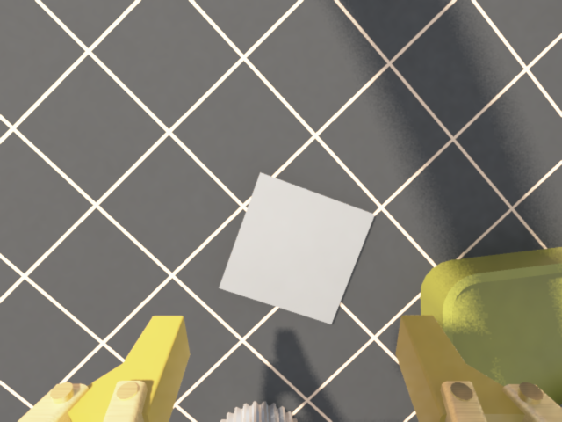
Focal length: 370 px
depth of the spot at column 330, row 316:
21 centimeters.
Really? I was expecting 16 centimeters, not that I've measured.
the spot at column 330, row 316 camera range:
21 centimeters.
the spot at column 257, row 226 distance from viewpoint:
20 centimeters.
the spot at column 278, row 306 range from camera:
21 centimeters.
